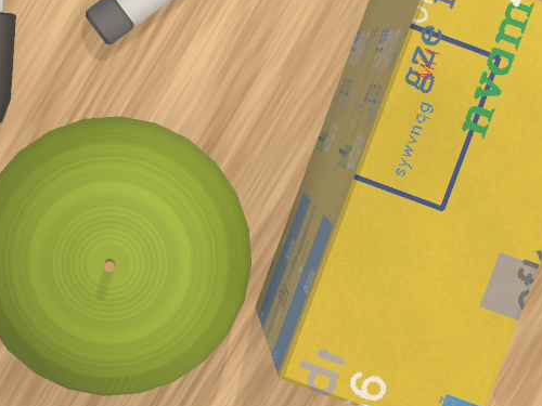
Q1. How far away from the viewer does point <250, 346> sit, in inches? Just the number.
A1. 34.9

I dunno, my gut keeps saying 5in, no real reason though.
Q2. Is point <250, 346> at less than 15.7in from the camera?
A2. No

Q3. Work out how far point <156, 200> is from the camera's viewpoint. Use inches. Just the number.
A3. 32.5

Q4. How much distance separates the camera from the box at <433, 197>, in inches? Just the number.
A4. 27.4

